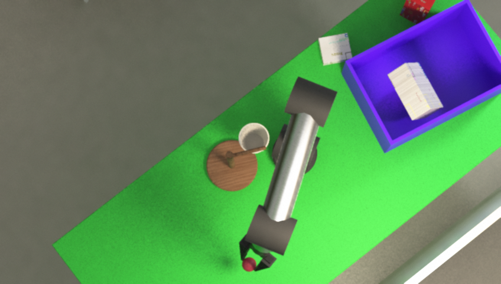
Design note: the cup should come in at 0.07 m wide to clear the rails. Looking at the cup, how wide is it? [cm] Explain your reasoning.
Depth ~ 309.2 cm
Edge pixels: (239, 138), (267, 133)
Size in pixels = sqrt((267 - 239)**2 + (138 - 133)**2) = 28 px
Focal length ~ 1140 px
True size = depth * size in pixels / focal length = 309.2 * 28 / 1140 = 7.6 cm
